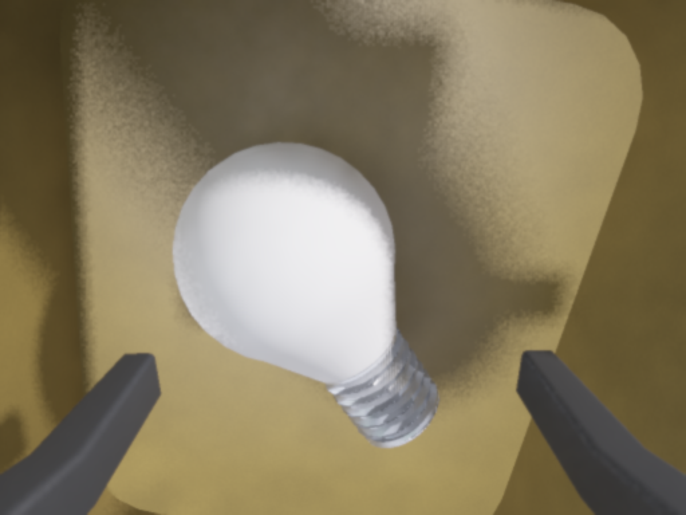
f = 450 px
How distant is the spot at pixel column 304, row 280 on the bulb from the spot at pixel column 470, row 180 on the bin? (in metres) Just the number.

0.07

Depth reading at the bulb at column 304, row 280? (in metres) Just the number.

0.087

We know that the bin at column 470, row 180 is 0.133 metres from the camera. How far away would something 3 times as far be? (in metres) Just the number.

0.399

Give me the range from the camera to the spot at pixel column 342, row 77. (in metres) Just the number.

0.123

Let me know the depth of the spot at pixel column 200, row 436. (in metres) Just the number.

0.166

